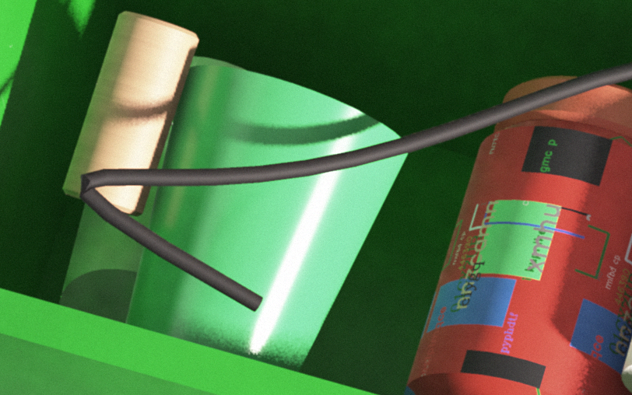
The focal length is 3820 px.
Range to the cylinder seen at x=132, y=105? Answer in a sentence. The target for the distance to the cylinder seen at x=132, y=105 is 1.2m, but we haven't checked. It's roughly 1.137m from the lens.
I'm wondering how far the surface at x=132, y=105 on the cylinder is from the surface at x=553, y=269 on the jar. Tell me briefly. 0.134m
